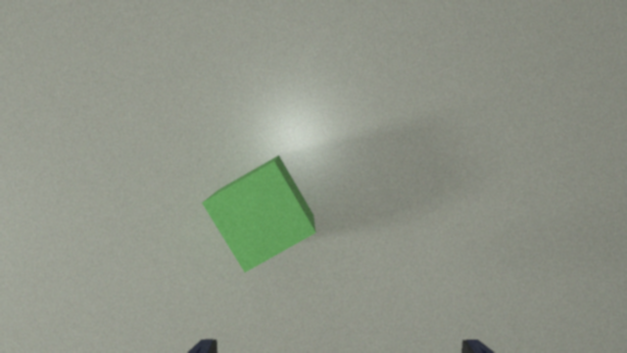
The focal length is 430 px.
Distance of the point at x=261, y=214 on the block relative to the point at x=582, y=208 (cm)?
16.5

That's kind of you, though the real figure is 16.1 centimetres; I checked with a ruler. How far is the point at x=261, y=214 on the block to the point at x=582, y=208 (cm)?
16.1

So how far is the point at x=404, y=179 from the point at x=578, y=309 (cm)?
11.5

